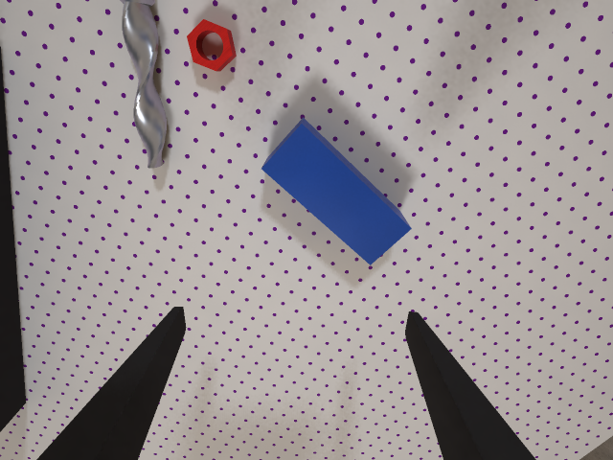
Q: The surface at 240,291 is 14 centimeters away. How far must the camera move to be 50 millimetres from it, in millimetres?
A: 90
